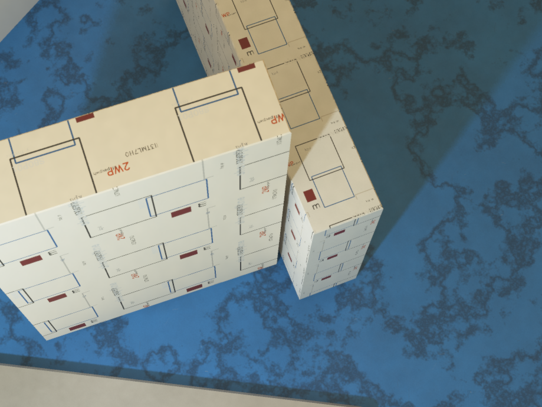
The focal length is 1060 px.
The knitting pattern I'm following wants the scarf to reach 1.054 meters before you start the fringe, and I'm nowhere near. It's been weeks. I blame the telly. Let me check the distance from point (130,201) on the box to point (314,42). about 0.382 meters
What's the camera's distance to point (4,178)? about 0.614 meters
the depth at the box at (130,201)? about 0.641 meters
